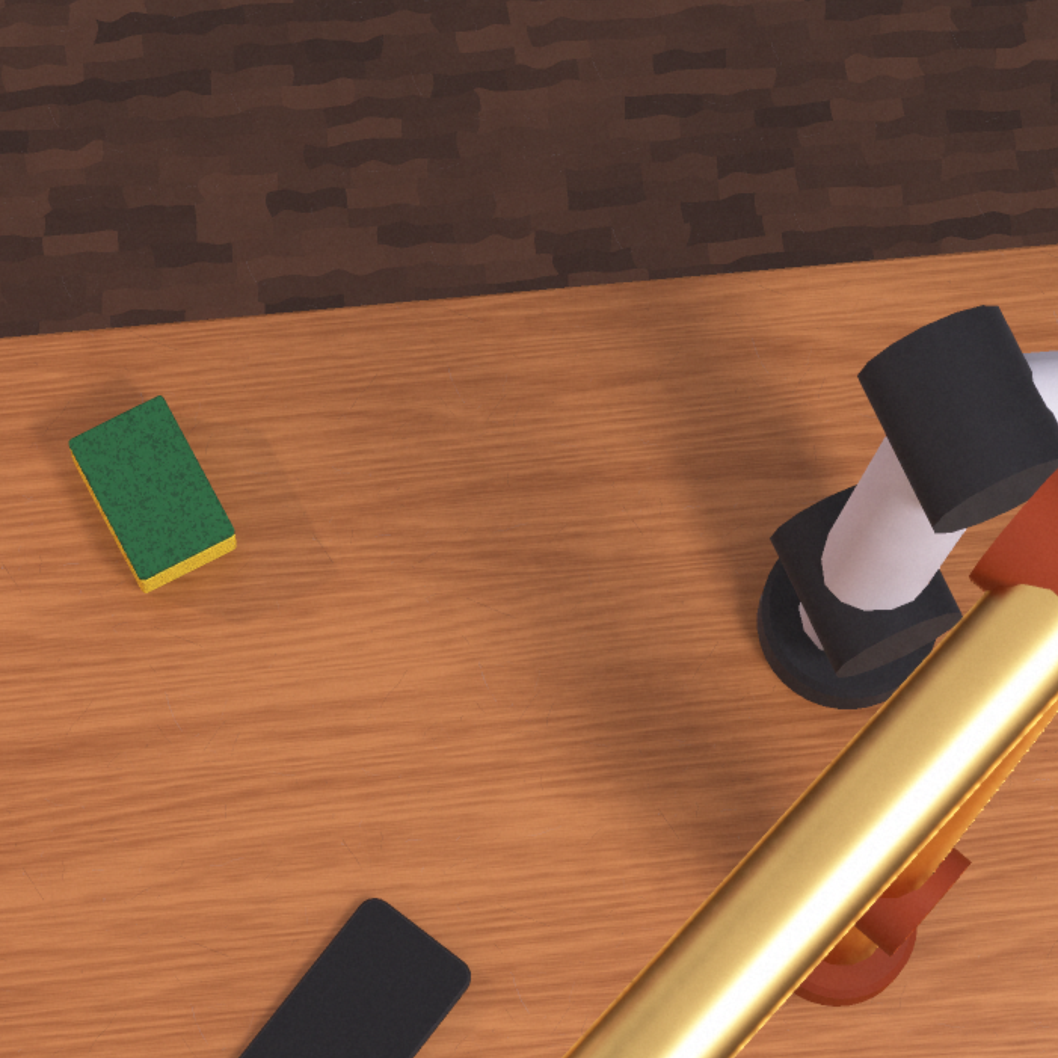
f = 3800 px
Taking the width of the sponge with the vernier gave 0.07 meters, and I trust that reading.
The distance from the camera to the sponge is 2.45 meters.
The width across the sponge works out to 0.07 meters.
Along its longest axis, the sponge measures 0.11 meters.
